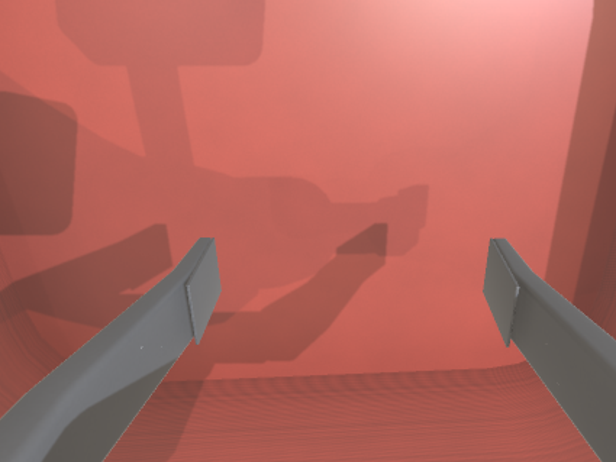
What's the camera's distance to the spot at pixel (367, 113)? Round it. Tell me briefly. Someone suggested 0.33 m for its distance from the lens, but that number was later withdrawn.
Maybe 0.17 m.
